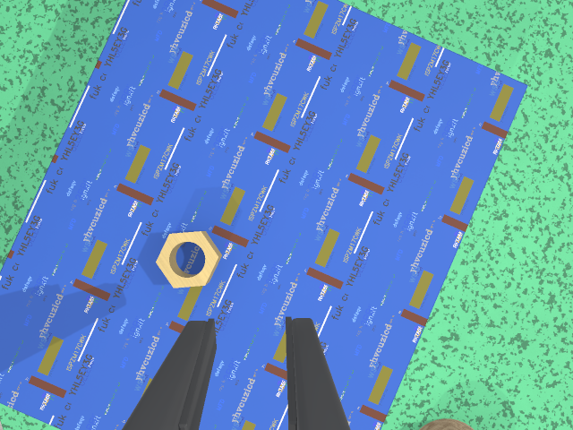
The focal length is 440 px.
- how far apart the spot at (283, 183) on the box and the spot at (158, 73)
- 84 millimetres
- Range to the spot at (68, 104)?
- 315 millimetres
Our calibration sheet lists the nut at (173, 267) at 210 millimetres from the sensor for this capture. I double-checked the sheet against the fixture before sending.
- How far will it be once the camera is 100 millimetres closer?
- 110 millimetres
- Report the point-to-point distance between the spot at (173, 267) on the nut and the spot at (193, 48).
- 111 millimetres
